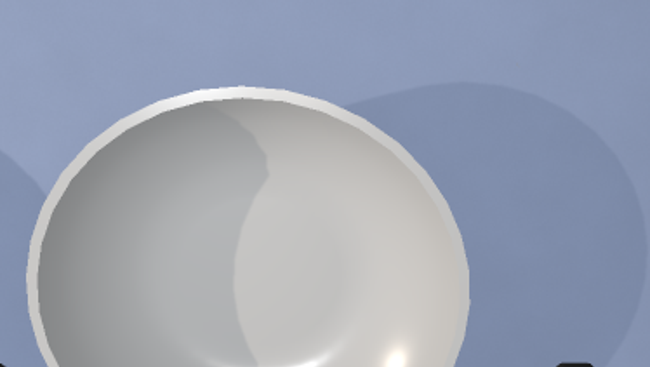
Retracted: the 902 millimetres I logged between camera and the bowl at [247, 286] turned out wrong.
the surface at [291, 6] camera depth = 177 millimetres.
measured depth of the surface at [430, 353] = 184 millimetres.
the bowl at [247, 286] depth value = 197 millimetres.
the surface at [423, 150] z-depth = 189 millimetres.
